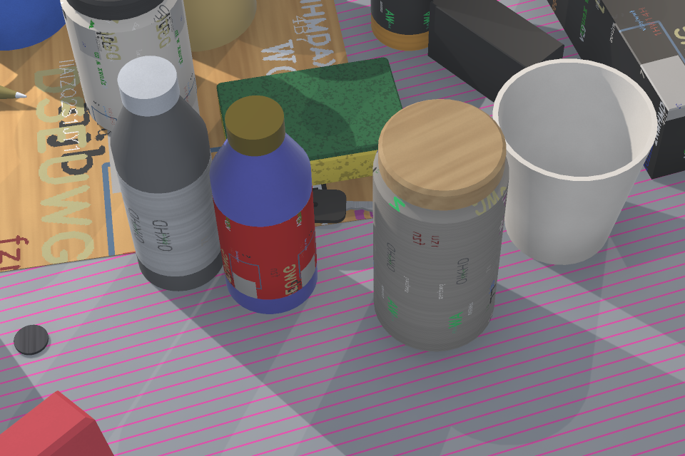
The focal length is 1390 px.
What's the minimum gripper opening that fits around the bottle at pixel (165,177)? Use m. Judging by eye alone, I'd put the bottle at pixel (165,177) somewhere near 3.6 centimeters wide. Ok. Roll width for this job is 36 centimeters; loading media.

about 0.05 m

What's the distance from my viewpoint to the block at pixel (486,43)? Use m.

about 0.86 m

